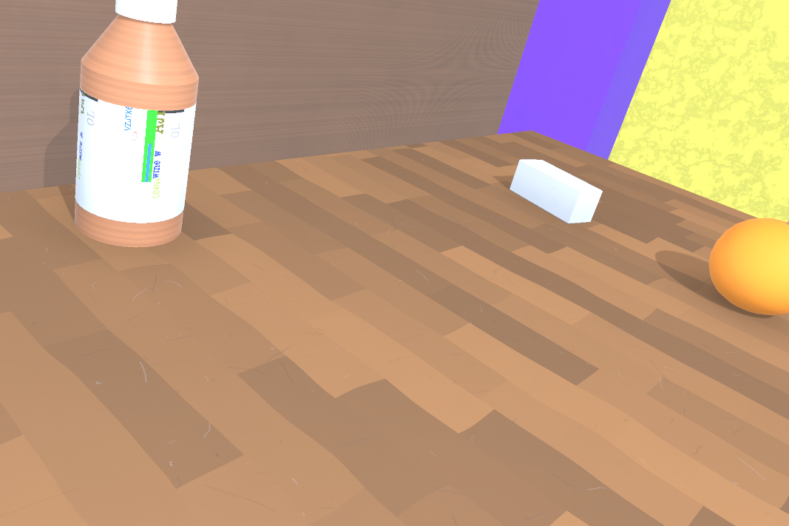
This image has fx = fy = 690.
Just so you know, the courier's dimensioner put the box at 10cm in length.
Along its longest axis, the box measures 10cm.
